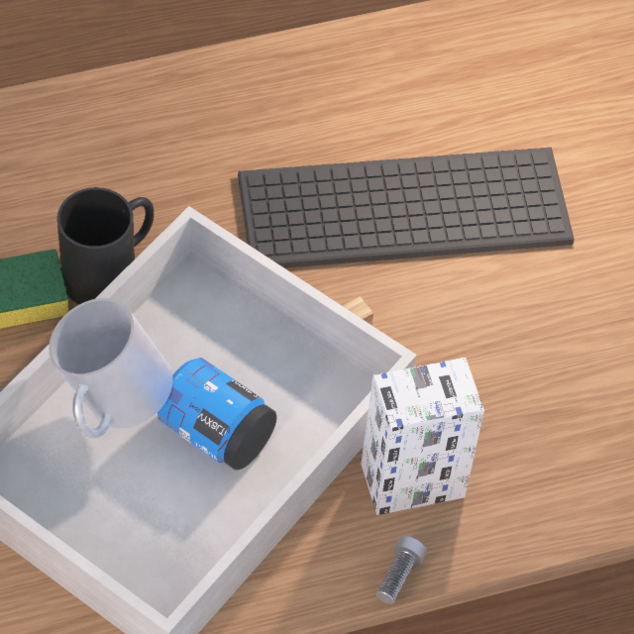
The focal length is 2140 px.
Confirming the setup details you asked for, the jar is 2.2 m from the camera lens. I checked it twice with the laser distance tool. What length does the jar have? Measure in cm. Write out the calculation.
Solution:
Distance ≈ 220.0 cm (as stated)
Edge pixels: (172, 384), (264, 446)
Size in the image = √((264 - 172)² + (446 - 384)²) = 111 px
Actual size = distance · size in the image / focal length = 220.0 · 111 / 2140 = 11.4 cm
